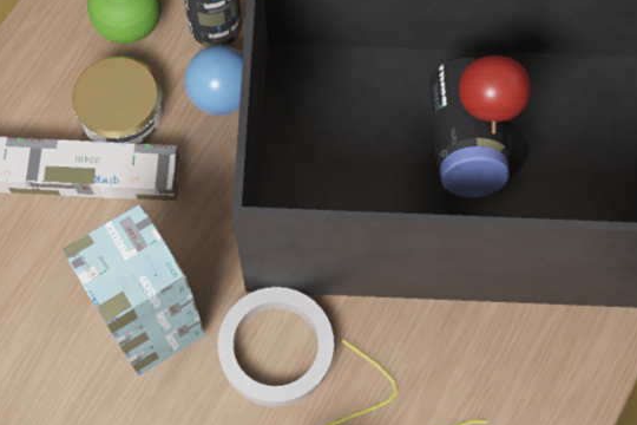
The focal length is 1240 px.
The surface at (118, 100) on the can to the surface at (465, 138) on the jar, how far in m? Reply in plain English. That's roughly 0.334 m.
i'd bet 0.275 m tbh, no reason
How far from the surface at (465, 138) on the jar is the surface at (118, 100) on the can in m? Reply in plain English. Straight line: 0.334 m.
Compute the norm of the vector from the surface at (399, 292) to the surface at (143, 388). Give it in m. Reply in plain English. Around 0.244 m.
